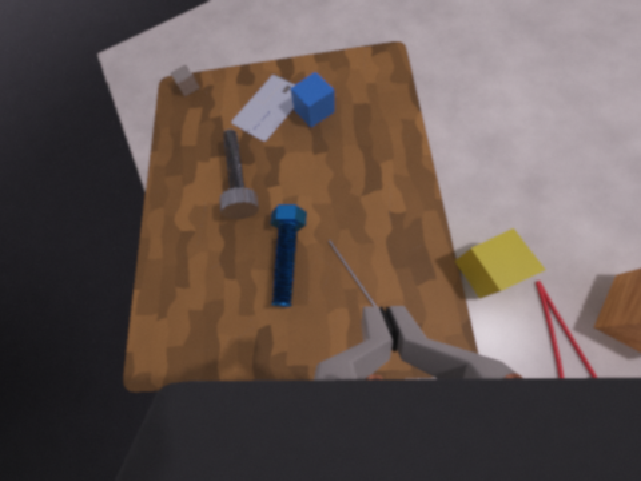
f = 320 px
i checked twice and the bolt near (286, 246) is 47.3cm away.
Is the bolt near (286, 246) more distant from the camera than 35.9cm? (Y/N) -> Y
